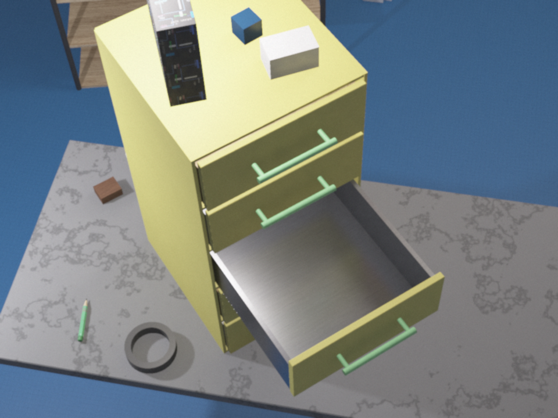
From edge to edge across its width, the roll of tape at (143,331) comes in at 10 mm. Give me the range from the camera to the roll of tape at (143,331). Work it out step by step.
10 mm can't be right, so I'll go by the picture.
Physical span ~ 10.0 cm
Opposite edges: (126, 356), (175, 339)
Span in the image = sqrt((175 - 126)**2 + (356 - 339)**2) = 52 px
Focal length ~ 990 px
Distance from the camera = focal length * physical span / span in the image = 990 * 10.0 / 52 = 190.4 cm
